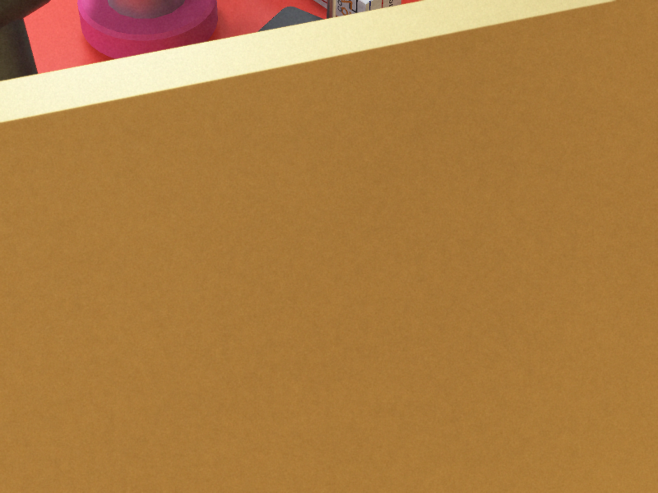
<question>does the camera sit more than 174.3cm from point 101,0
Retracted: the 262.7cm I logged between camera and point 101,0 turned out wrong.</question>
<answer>nope</answer>
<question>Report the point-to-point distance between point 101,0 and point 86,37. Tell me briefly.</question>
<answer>Looks like 3.9cm.</answer>
